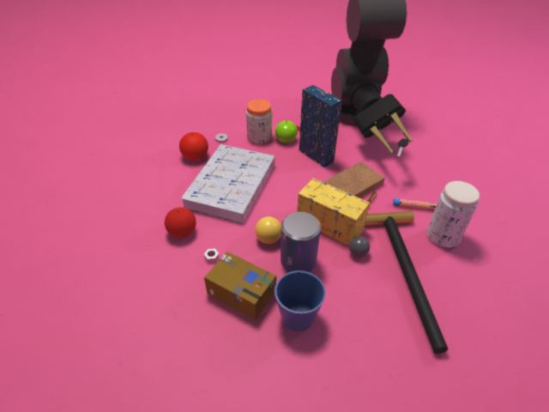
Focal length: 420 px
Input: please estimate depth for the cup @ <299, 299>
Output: 78.6 centimetres.
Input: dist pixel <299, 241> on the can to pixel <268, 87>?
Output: 76.4 centimetres.
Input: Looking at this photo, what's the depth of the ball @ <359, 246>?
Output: 84.7 centimetres.
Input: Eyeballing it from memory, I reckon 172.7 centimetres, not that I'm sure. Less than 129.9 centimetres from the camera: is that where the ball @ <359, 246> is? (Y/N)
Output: Y.
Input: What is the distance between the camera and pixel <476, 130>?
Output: 121.2 centimetres.
